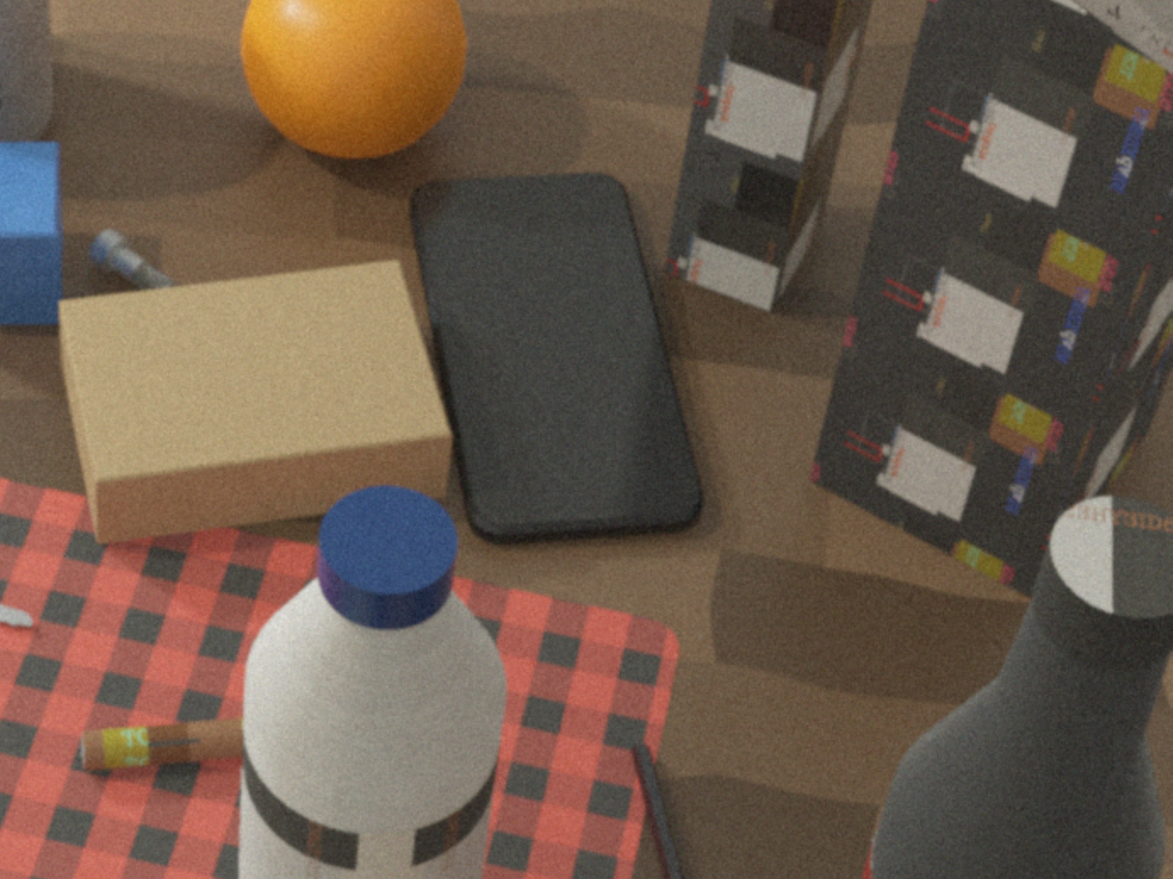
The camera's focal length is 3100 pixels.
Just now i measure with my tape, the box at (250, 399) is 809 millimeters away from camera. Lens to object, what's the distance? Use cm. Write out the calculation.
Depth = 80.9 cm (given)
Answer: 80.9 cm
